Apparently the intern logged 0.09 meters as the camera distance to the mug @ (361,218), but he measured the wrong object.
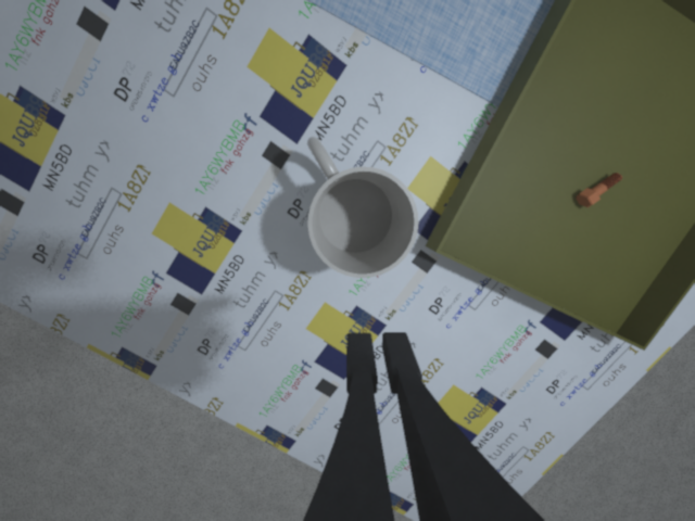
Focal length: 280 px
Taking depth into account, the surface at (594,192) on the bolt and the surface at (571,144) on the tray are 0.052 meters apart.
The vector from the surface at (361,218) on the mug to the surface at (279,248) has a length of 0.089 meters.
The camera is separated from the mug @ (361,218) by 0.285 meters.
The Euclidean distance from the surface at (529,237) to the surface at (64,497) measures 1.873 meters.
